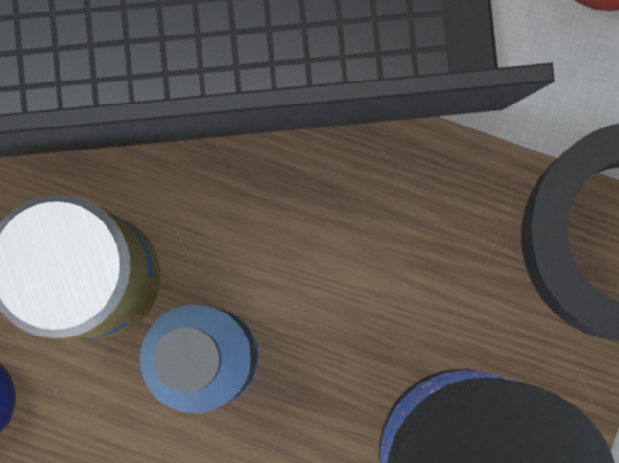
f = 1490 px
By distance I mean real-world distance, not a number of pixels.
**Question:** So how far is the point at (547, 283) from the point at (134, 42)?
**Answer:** 25.4 cm

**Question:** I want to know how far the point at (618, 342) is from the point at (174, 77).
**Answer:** 27.7 cm

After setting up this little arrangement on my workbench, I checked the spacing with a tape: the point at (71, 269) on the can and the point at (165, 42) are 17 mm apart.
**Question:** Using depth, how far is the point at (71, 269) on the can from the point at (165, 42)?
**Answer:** That 17 mm doesn't fit this picture. I'd estimate 16.9 cm.

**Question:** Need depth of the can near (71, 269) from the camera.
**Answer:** 68.6 cm

